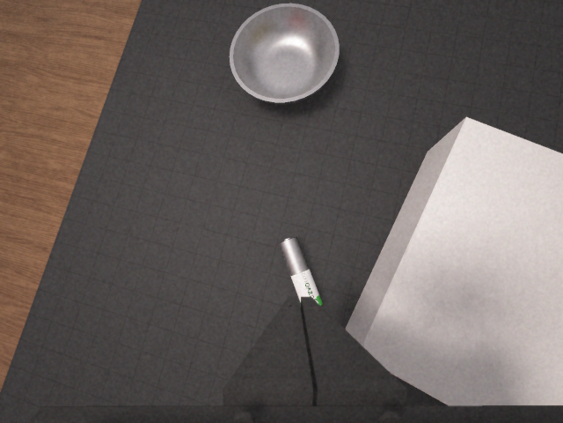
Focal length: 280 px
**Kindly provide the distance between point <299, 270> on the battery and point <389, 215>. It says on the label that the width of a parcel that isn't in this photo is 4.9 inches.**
3.1 inches

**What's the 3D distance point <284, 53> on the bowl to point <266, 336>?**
8.7 inches

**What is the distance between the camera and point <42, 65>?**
47.5 inches

